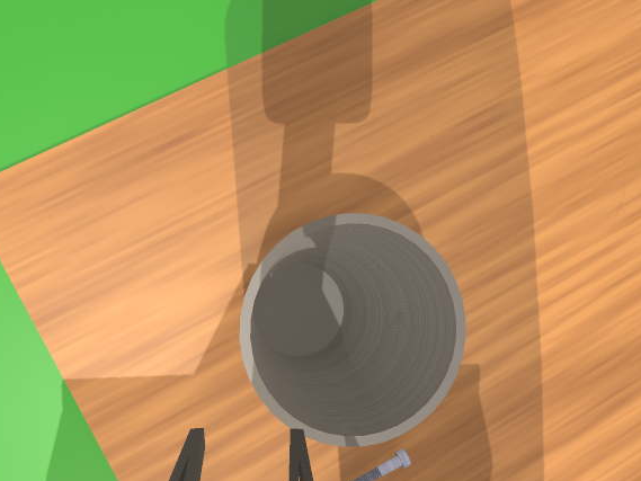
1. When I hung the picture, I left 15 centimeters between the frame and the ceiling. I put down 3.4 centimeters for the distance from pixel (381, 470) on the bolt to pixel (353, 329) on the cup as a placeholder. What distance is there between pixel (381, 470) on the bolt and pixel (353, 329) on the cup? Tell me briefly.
It comes to 6.8 centimeters.
